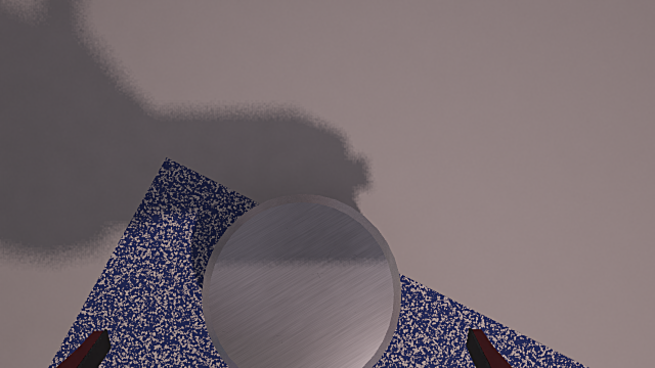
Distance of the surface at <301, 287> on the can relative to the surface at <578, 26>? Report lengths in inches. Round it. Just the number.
8

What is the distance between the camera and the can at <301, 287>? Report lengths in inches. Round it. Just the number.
7

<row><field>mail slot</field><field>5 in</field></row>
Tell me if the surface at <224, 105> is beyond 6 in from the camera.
yes

